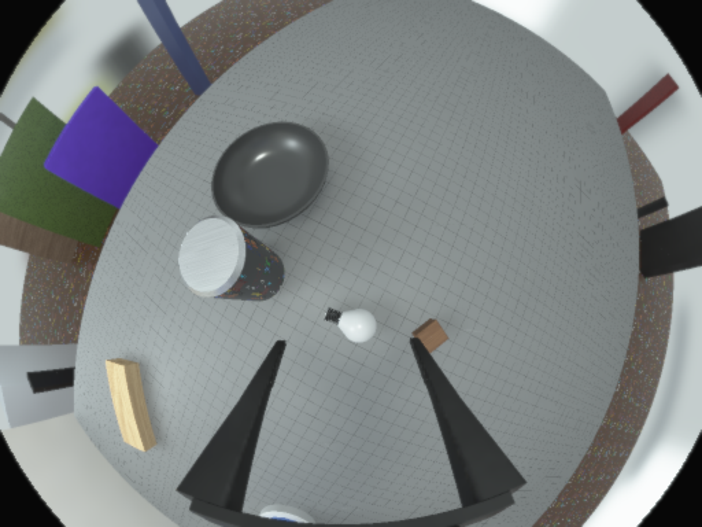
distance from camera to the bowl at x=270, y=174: 0.301 m
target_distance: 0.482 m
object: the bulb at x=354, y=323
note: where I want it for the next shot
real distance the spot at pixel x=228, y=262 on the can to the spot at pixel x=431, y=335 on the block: 0.213 m
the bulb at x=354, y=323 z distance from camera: 0.239 m
